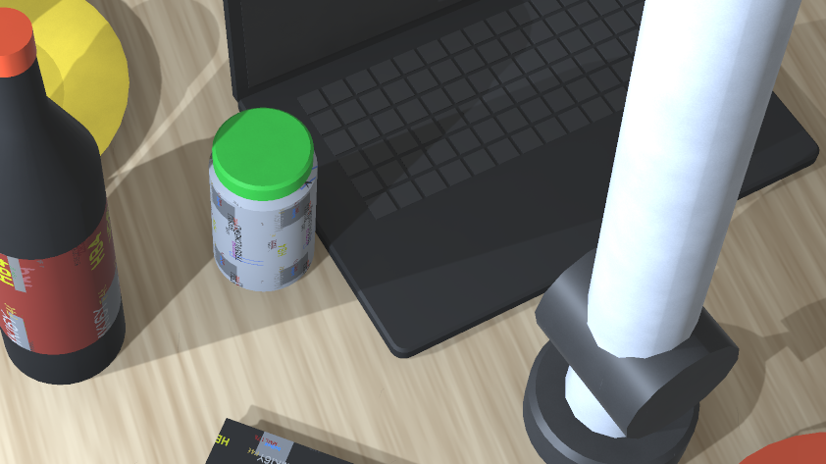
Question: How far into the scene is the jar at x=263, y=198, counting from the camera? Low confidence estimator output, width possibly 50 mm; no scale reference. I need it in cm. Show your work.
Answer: Real size ≈ 6.2 cm
Edges: (211, 199), (315, 199)
Size in pixels = 315 − 211 = 104 px
Focal length ≈ 1720 px
Distance from the camera = focal length × real size / size in pixels = 1720 × 6.2 / 104 = 102.5 cm
